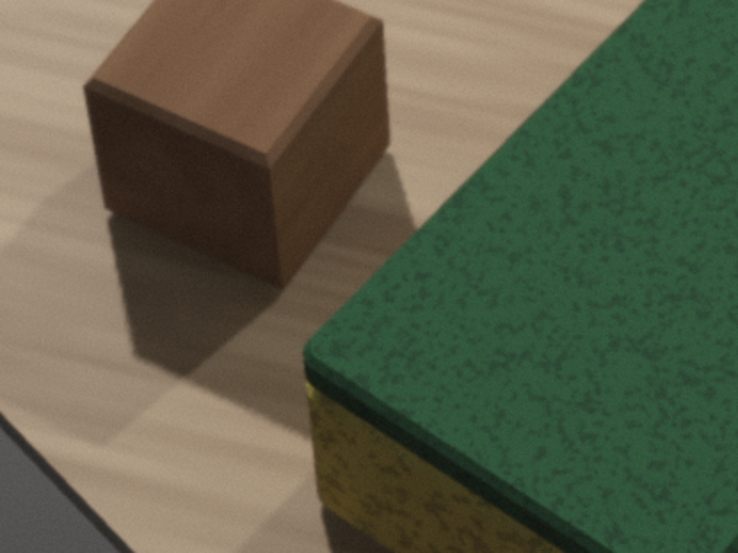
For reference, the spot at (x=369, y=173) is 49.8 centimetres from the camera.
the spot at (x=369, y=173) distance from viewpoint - 49.8 centimetres
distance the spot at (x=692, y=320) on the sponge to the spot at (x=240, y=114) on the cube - 7.7 centimetres
